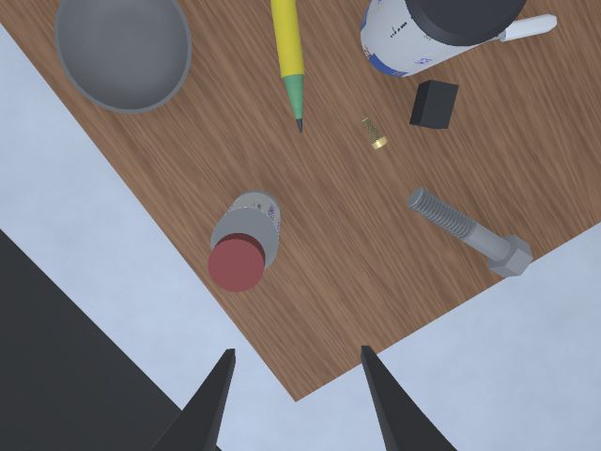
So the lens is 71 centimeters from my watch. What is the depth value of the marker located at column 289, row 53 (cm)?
28.9
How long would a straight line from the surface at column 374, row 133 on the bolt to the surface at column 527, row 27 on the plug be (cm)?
13.9
